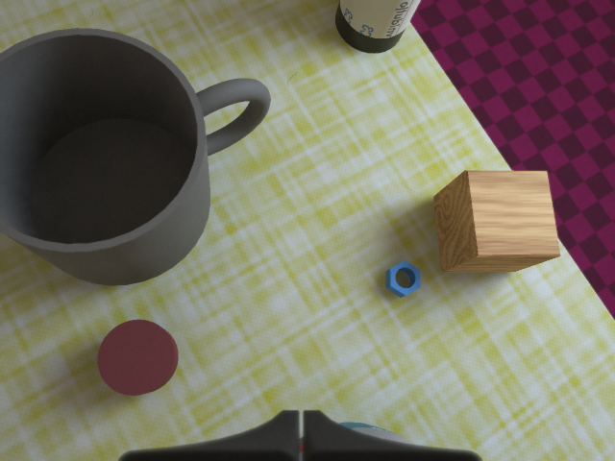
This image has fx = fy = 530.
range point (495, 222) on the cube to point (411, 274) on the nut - 5.2 centimetres.
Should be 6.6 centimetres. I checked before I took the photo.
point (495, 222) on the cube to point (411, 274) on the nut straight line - 6.6 centimetres.
